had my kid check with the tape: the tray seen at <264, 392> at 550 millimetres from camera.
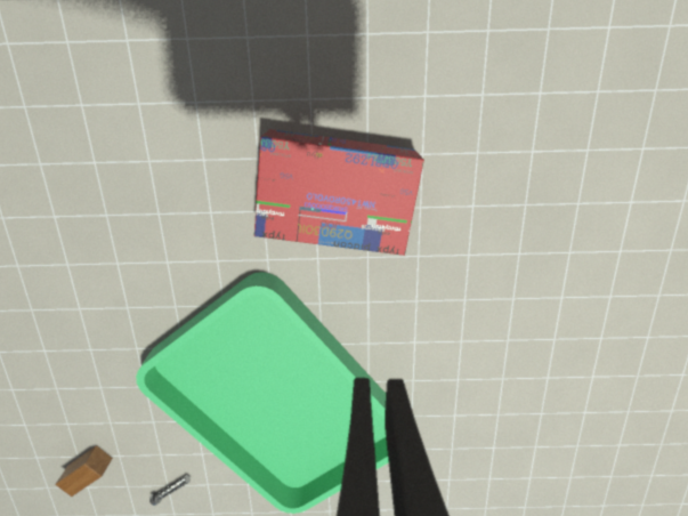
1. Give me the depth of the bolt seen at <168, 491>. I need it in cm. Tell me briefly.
It's 59.9 centimetres away.
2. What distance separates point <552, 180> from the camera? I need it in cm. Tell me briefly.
The depth is 46.1 centimetres.
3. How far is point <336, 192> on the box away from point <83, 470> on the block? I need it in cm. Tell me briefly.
Straight line: 46.9 centimetres.
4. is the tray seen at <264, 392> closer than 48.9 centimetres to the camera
No
